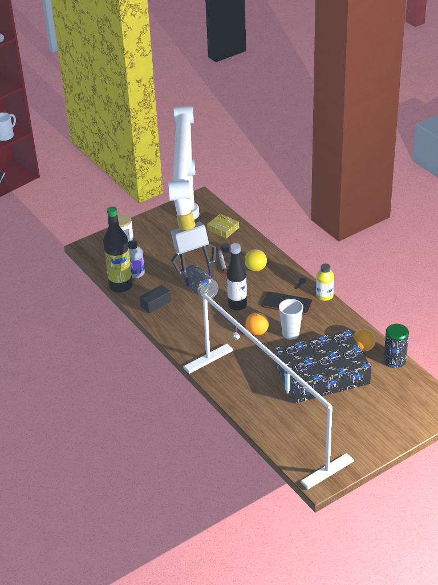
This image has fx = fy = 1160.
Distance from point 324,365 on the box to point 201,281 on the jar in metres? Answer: 0.44
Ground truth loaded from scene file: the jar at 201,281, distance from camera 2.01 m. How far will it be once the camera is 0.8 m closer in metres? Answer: 1.21
